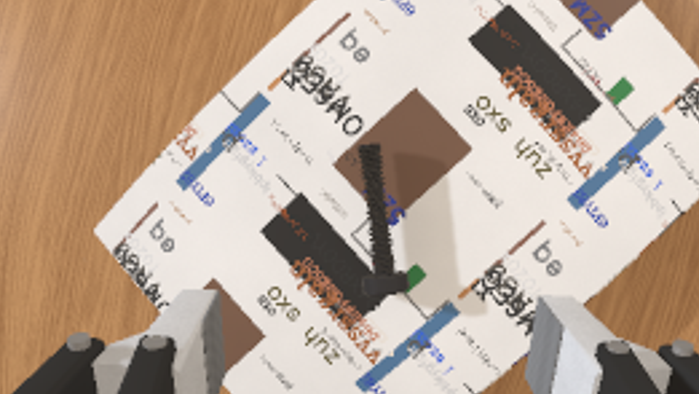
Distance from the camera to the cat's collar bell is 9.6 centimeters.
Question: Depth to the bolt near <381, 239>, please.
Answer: 18.8 centimeters

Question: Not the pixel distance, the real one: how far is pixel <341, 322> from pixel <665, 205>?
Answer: 11.9 centimeters

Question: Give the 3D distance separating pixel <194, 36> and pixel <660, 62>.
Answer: 17.6 centimeters

